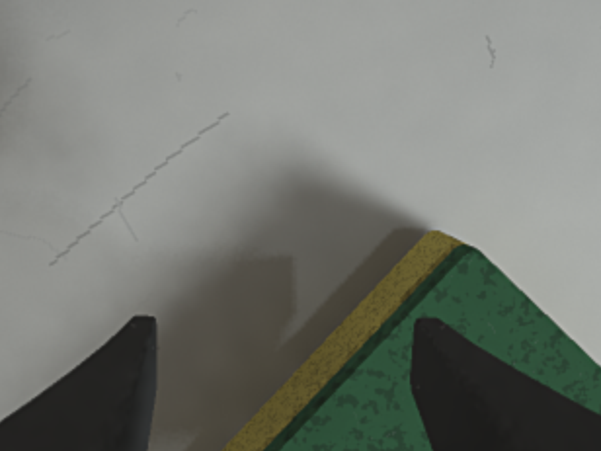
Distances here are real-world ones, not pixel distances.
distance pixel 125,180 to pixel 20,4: 46 mm
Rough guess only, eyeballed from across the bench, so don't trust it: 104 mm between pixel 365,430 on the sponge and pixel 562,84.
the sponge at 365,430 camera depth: 188 mm
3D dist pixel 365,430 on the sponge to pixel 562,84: 95 mm
